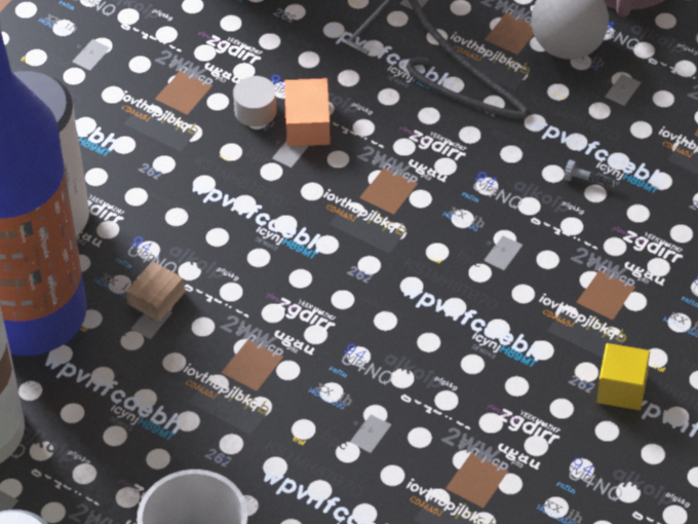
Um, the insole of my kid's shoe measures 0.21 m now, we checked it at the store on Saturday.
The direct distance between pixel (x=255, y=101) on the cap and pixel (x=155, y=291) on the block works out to 0.18 m.
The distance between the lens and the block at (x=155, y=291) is 1.75 m.
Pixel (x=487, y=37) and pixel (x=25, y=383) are 0.44 m apart.
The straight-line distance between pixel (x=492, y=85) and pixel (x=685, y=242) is 0.19 m.
